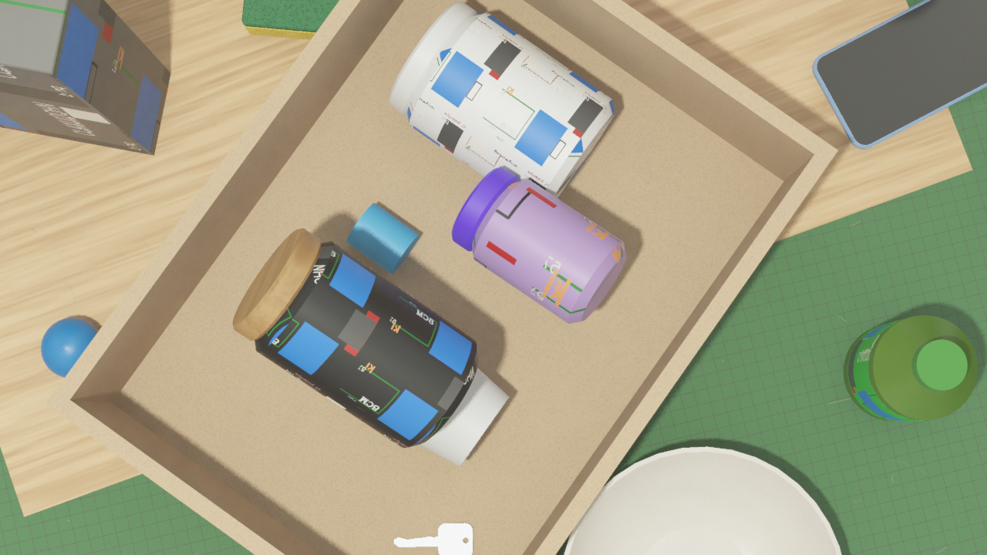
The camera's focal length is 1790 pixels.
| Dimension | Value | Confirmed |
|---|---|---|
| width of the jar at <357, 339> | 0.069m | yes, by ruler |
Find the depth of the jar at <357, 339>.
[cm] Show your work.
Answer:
Physical size = 6.9 cm (your figure)
Edge pixels: (321, 394), (394, 284)
Size in pixels = √((394 − 321)² + (394 − 284)²) = 132 px
Distance = focal length × physical size ÷ size in pixels = 1790 × 6.9 ÷ 132 = 93.6 cm
